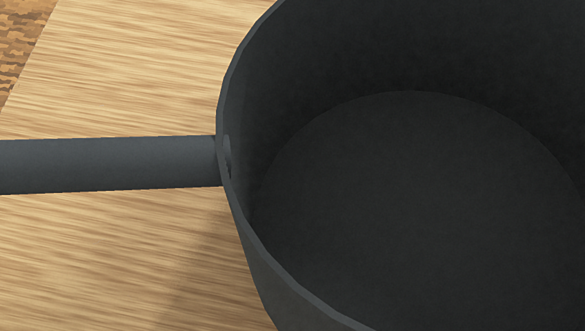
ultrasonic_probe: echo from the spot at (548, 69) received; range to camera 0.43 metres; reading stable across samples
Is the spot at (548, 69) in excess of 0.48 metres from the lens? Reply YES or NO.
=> NO
